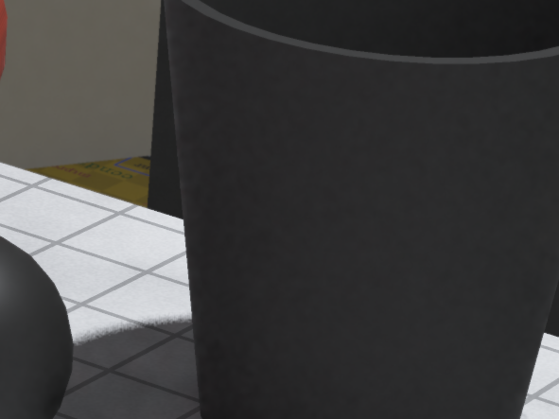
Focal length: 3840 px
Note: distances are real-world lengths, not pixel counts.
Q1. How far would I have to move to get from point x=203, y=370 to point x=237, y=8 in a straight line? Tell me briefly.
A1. It comes to 0.066 m.

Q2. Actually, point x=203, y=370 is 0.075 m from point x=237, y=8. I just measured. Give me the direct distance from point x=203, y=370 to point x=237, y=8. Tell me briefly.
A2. 0.075 m

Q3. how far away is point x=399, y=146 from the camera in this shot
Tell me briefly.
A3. The camera is 0.723 m from point x=399, y=146.

